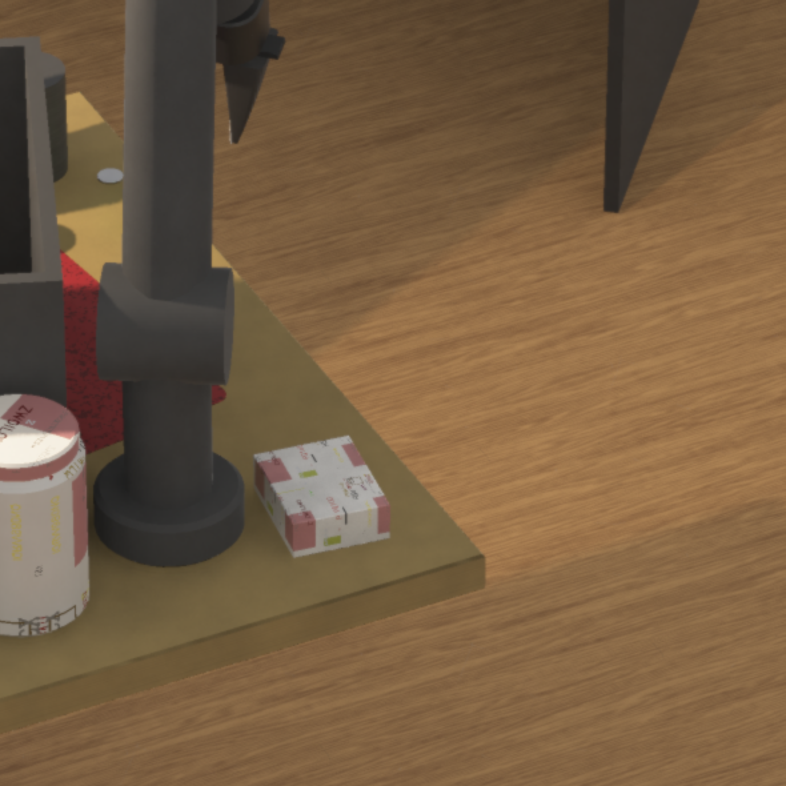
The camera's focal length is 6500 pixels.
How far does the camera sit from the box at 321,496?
435 cm.
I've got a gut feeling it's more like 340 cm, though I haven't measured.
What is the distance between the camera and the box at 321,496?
435 cm.
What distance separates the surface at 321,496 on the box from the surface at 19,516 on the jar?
24 cm.
